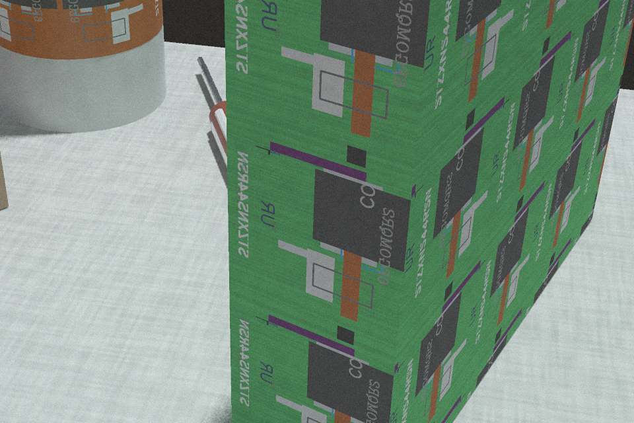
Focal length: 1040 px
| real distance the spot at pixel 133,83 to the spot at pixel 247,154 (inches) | 10.4 |
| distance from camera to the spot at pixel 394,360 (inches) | 11.1 |
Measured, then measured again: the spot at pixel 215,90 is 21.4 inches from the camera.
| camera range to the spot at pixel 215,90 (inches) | 21.4 |
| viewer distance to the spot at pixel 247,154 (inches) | 10.9 |
